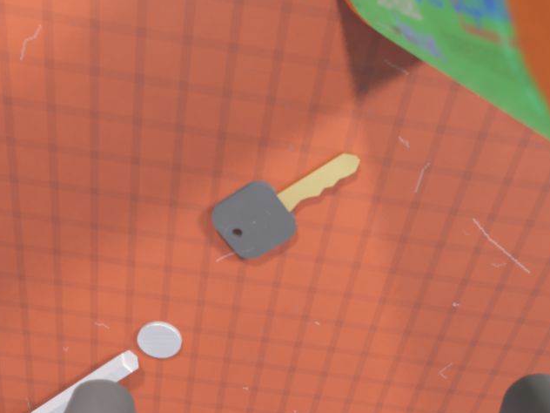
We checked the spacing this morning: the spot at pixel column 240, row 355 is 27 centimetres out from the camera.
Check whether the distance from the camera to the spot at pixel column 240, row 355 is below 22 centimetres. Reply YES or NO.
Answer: NO.
